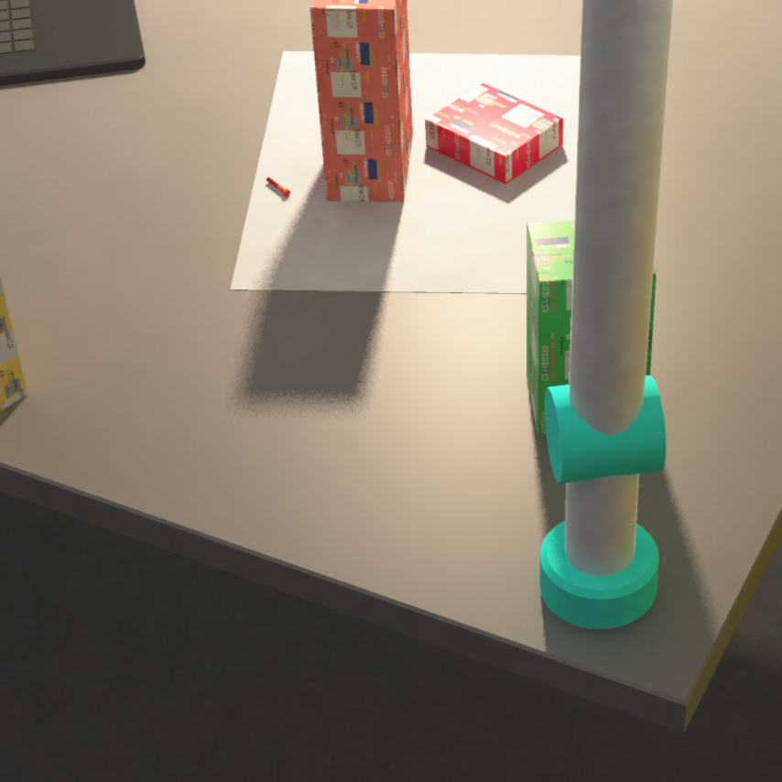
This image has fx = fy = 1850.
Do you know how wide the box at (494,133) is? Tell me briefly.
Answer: For the box at (494,133), the width is 0.1 m.
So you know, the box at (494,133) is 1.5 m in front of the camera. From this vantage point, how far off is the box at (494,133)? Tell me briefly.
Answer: Along the camera's viewing axis, the box at (494,133) is 1.5 m out.
